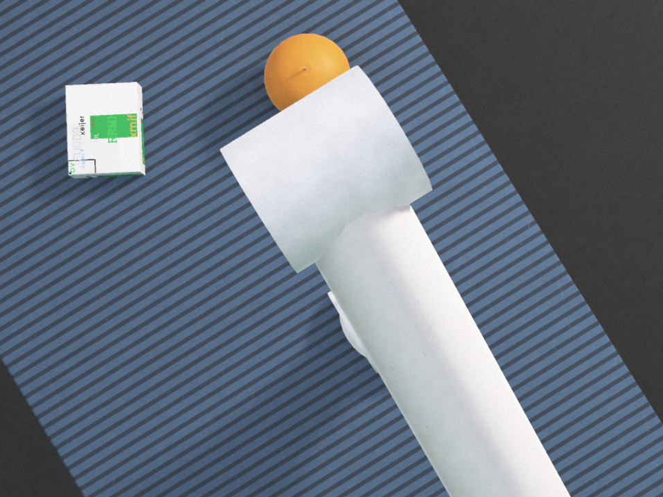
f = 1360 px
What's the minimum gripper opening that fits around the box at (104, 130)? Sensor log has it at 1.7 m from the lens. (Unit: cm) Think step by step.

Depth = 170.0 cm (from the question)
Opposite edges: (66, 131), (143, 128)
Size in pixels = √((143 - 66)² + (131 - 128)²) = 77 px
Actual size = depth · size in pixels / focal length = 170.0 · 77 / 1360 = 9.6 cm
